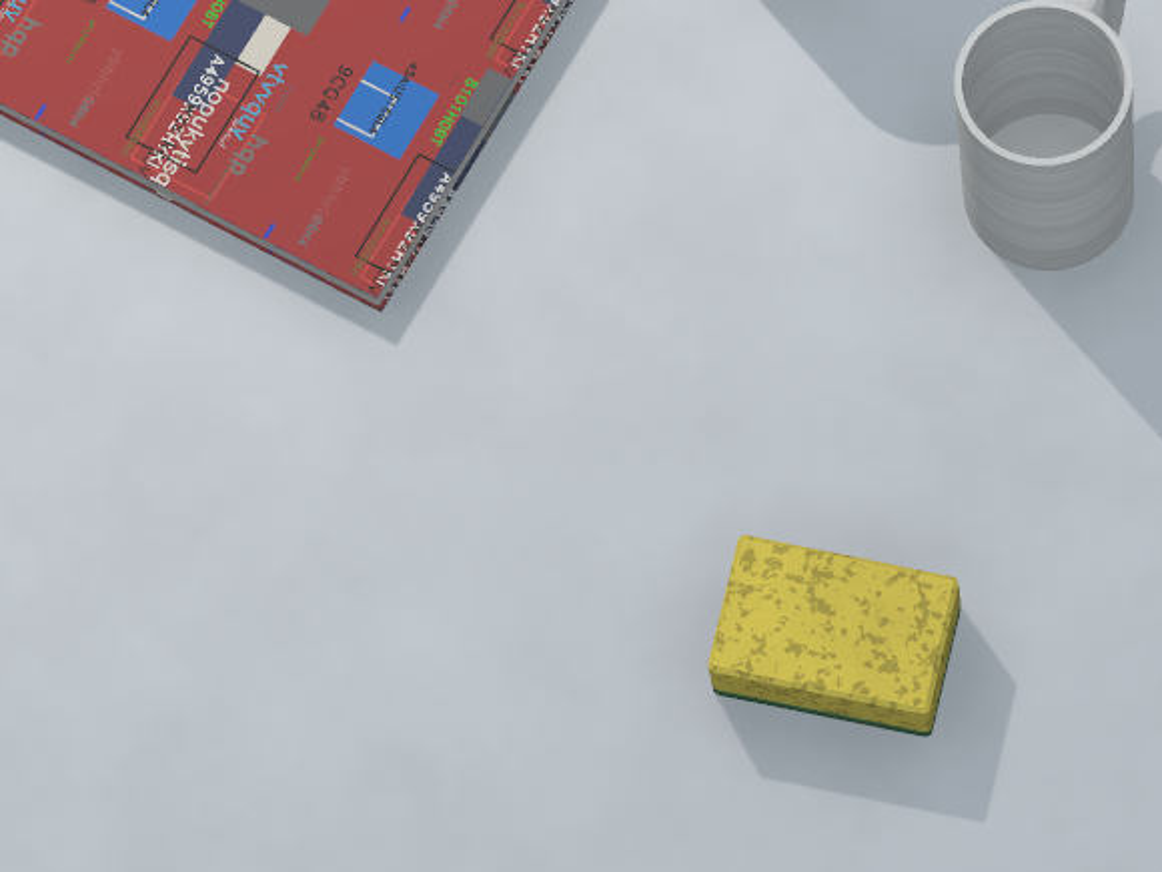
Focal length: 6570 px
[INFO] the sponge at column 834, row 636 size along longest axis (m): 0.09
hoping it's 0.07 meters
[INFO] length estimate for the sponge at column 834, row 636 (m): 0.09
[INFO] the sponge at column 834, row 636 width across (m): 0.06
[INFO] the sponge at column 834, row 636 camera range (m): 2.55
